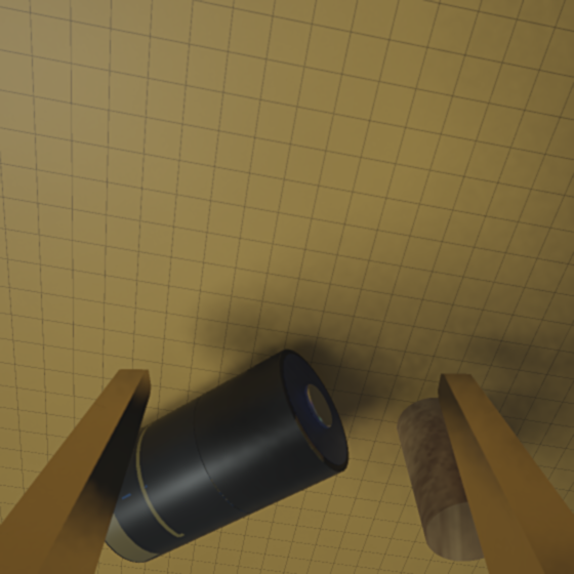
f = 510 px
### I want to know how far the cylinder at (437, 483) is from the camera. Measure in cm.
12

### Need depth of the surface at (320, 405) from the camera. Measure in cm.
12.6

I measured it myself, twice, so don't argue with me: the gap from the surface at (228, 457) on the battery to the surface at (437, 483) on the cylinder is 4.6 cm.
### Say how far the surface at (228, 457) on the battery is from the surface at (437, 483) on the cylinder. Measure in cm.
4.6

